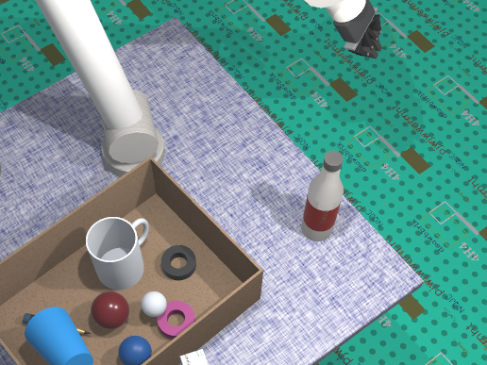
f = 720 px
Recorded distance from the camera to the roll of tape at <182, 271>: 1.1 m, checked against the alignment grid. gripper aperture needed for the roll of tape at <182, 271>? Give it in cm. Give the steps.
Distance ≈ 110.0 cm (from the question)
Endpoints: (161, 262), (195, 262)
Size in pixels = 195 − 161 = 34 px
Real size = distance × size in pixels ÷ focal length = 110.0 × 34 ÷ 720 = 5.2 cm
